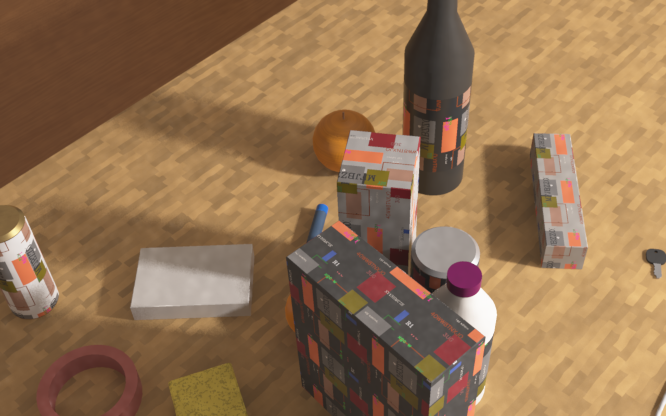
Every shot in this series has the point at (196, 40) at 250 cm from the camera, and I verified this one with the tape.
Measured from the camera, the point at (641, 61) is 122.3 cm away.
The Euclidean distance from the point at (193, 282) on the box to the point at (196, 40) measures 166.7 cm.
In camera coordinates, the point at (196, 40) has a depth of 250 cm.
